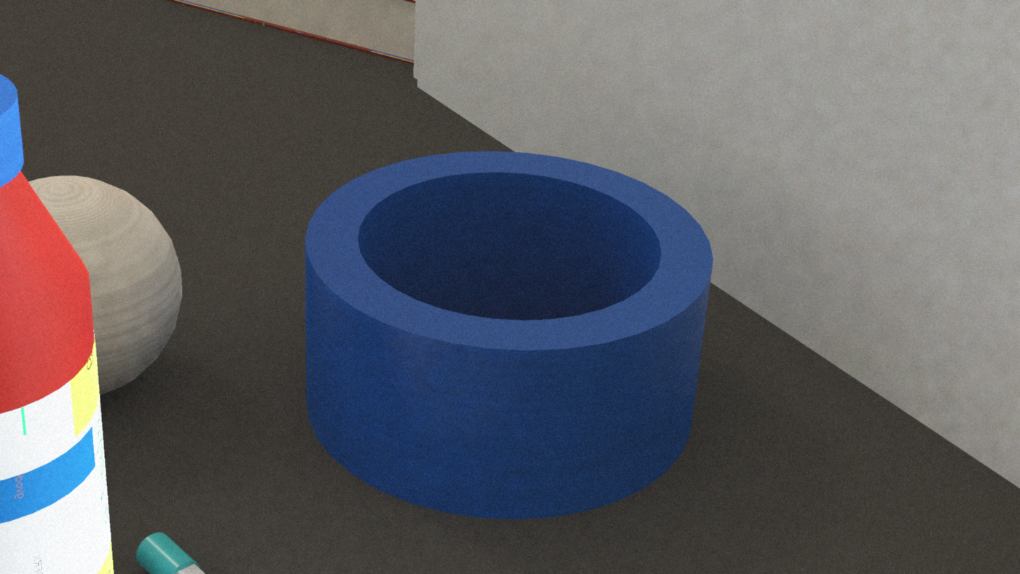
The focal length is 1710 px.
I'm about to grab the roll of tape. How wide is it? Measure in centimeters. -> 10
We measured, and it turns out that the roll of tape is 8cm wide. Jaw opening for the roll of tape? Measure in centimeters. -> 8
